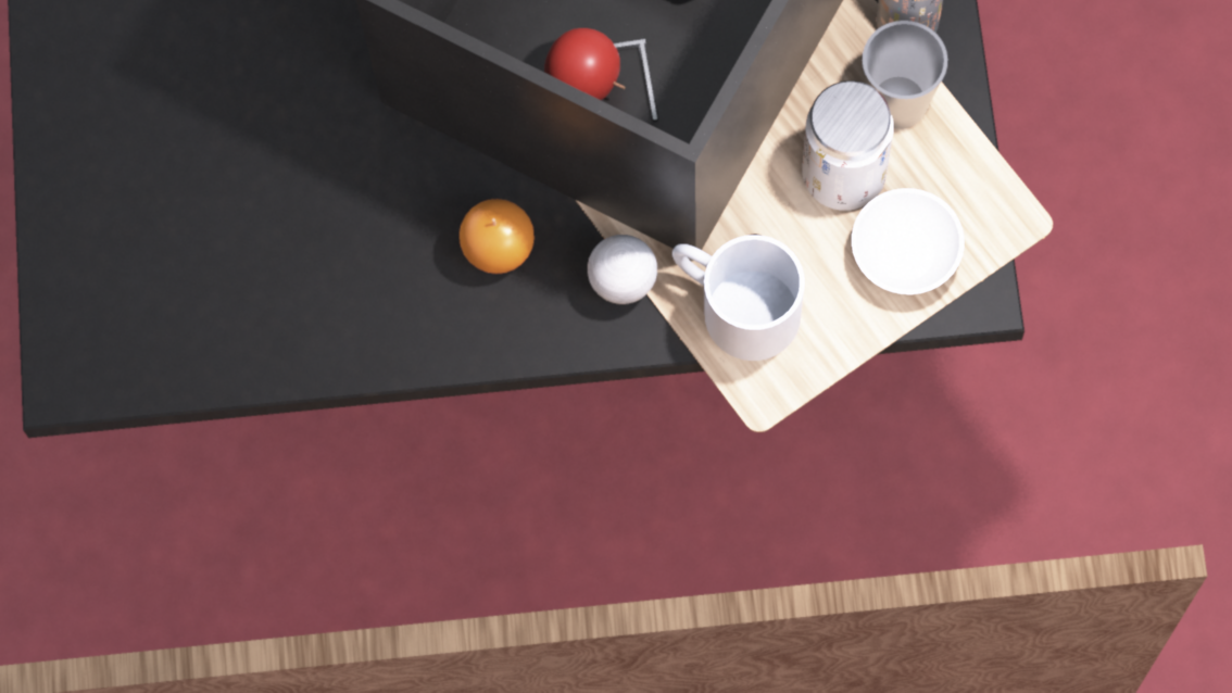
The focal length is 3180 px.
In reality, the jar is 0.07 m wide.
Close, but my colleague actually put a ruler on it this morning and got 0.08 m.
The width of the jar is 0.08 m.
